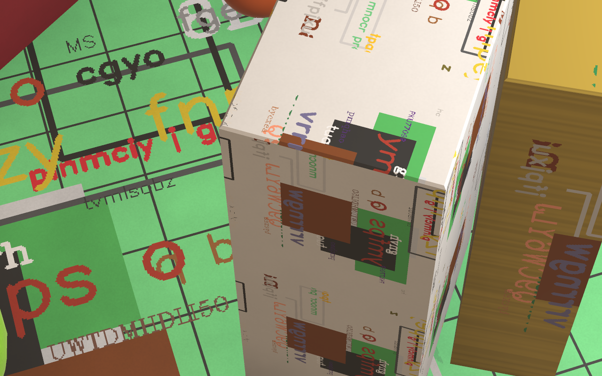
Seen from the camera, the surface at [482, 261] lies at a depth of 45.1 centimetres.
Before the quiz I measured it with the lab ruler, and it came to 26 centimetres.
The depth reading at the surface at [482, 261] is 26 centimetres.
